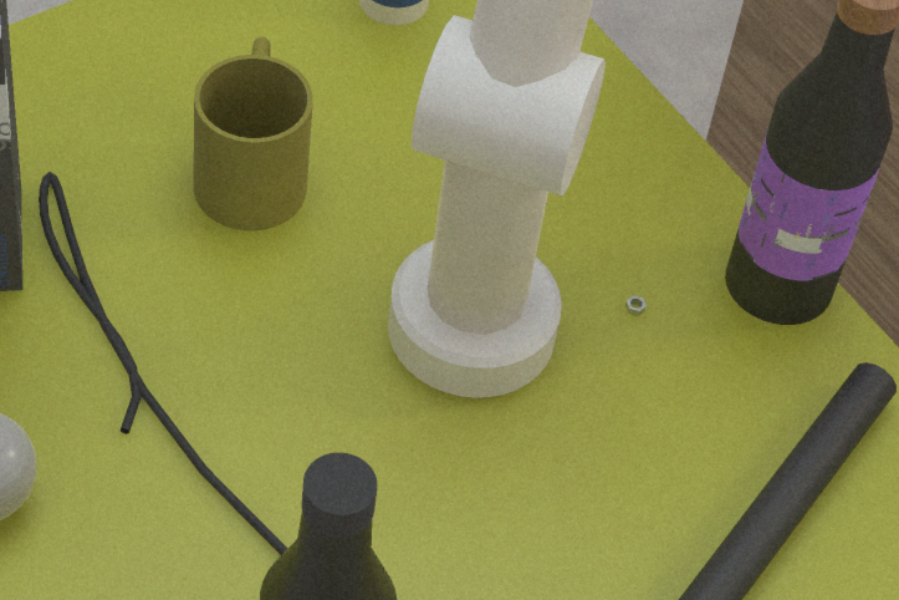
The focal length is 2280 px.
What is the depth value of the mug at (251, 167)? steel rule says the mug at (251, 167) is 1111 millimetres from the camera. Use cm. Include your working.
Distance from the camera ≈ 111.1 cm, as given
So the depth is 111.1 cm.
